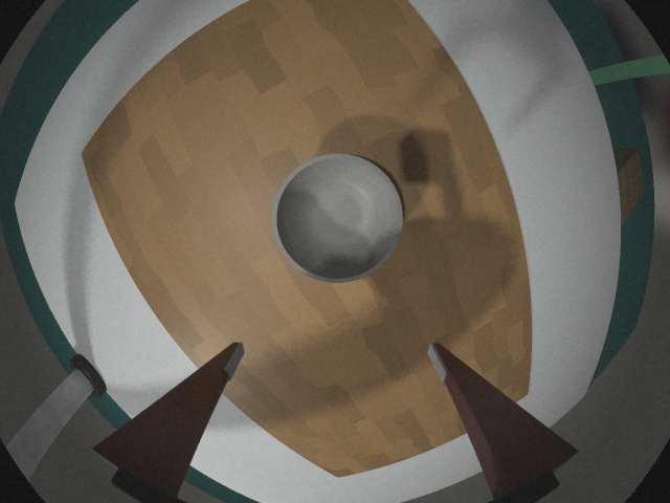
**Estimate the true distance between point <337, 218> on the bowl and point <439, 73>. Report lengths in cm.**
14.6 cm.

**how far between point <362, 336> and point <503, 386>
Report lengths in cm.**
24.1 cm.

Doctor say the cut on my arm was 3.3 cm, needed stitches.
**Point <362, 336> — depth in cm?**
20 cm.

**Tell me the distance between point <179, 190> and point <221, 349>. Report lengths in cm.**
15.2 cm.

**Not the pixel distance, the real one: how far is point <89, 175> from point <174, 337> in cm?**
20.3 cm.

